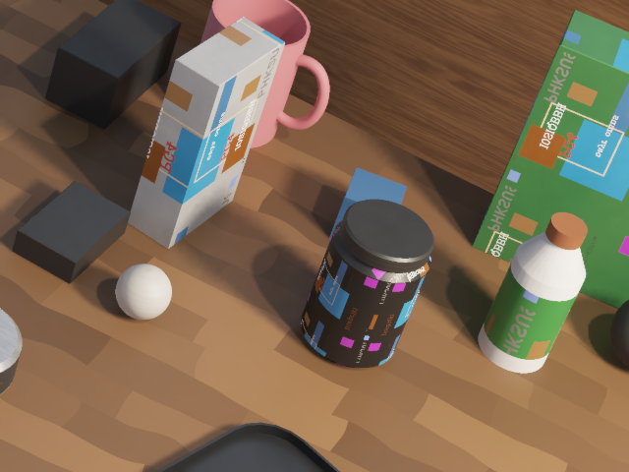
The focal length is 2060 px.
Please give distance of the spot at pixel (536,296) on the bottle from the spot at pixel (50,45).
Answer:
51 centimeters
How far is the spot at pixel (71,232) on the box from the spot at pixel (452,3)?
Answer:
67 centimeters
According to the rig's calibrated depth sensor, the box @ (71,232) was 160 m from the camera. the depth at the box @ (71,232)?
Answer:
It looks closer to 160 centimeters, so I'd double-check that 160 m.
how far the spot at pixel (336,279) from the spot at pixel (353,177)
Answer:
18 centimeters
